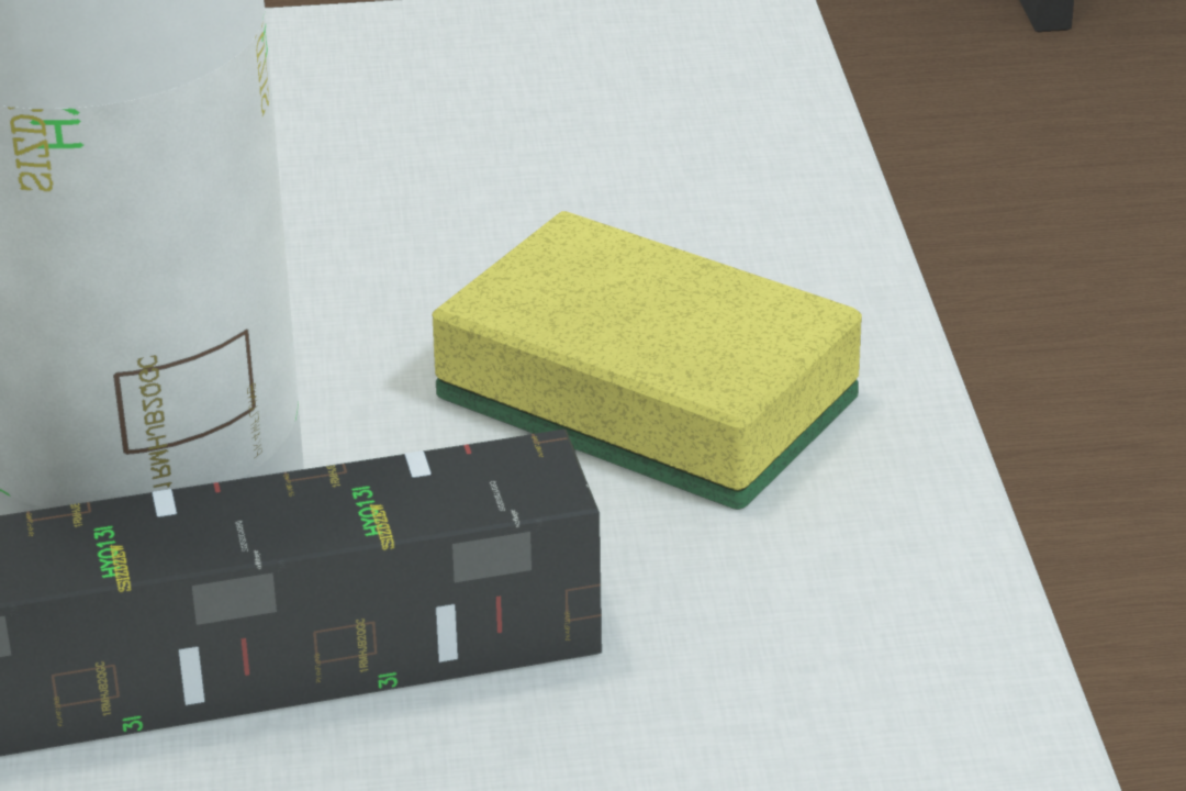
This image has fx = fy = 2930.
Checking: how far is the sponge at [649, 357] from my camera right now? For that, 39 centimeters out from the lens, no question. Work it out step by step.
Depth = 39.0 cm (your figure)
So the depth is 39.0 cm.
